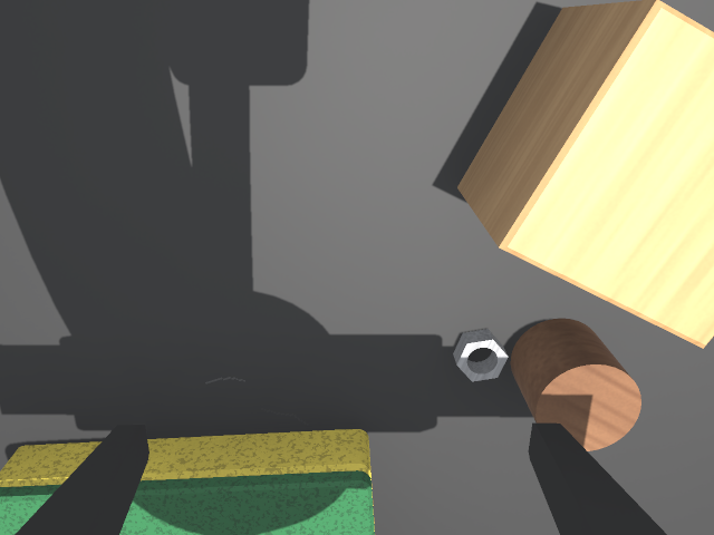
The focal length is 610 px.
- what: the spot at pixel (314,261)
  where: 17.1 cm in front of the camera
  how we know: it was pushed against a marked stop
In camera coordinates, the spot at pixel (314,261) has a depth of 17.1 cm.
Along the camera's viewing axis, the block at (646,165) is 11.2 cm out.
